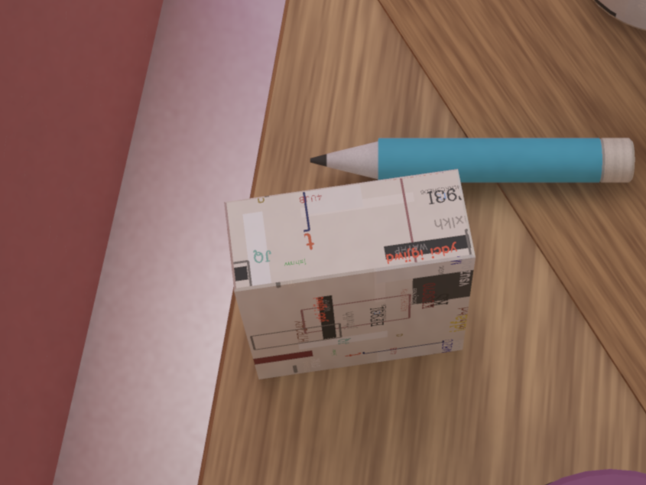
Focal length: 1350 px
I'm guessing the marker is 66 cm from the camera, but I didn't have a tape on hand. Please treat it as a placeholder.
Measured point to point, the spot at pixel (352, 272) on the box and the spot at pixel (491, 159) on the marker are 11 cm apart.
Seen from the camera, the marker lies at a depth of 51 cm.
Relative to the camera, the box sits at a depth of 41 cm.
